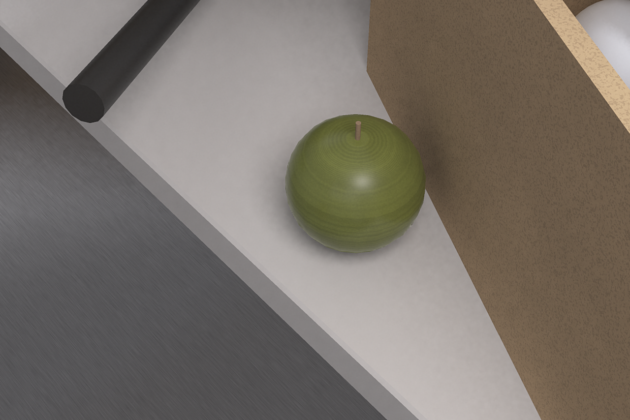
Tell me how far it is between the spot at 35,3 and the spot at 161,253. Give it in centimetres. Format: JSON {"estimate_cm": 82.7}
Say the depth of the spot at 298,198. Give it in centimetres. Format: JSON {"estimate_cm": 44.1}
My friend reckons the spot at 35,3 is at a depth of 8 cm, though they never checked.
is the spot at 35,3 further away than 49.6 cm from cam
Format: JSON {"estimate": true}
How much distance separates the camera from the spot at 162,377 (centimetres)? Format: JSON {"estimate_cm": 126.5}
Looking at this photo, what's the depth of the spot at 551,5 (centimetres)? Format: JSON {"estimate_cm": 32.8}
